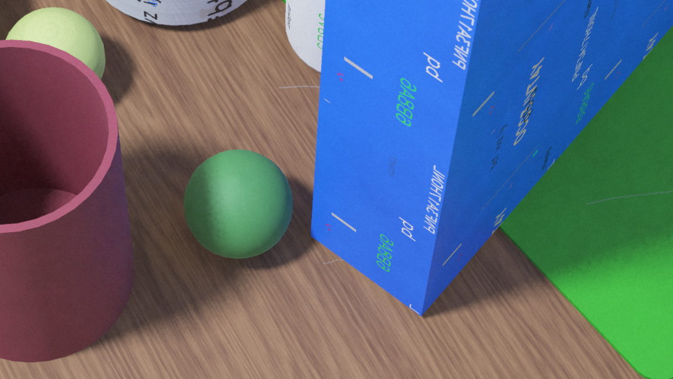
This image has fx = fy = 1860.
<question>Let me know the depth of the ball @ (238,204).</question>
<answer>Approximately 67.2 centimeters.</answer>
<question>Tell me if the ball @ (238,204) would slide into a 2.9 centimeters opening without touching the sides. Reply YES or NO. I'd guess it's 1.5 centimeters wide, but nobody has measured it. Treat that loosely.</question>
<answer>NO</answer>
